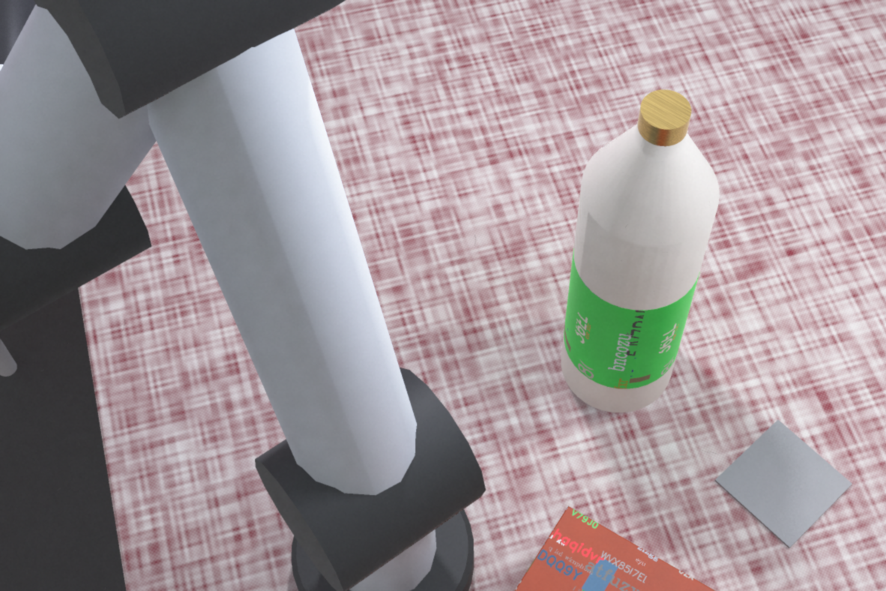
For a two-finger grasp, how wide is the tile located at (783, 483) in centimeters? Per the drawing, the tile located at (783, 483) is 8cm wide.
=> 8 centimetres
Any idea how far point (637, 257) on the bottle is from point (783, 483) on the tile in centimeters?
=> around 28.8 centimetres
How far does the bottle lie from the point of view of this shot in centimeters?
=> around 90.7 centimetres
